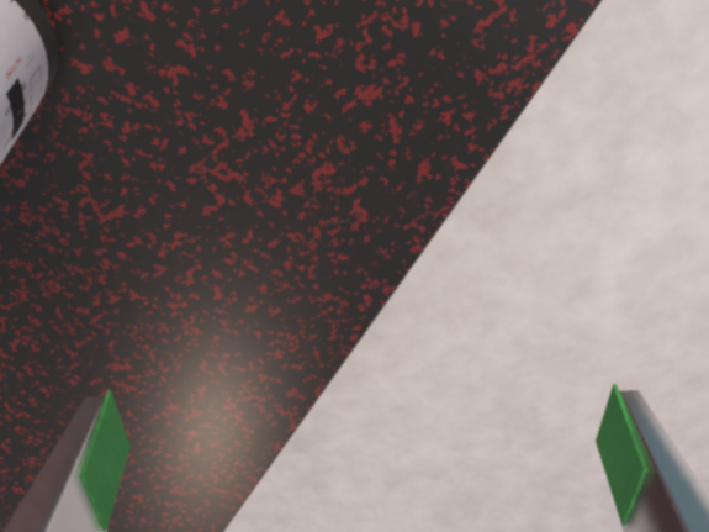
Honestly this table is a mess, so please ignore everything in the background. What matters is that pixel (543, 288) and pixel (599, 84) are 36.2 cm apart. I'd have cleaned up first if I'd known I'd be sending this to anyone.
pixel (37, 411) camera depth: 44.3 cm
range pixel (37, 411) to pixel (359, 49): 29.6 cm
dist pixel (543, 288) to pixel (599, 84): 36.2 cm
